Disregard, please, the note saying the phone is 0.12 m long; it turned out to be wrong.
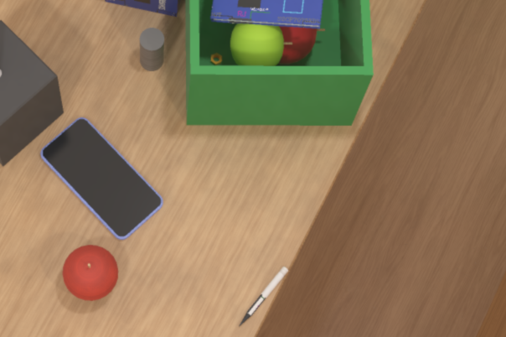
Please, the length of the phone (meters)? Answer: 0.15 m or so.
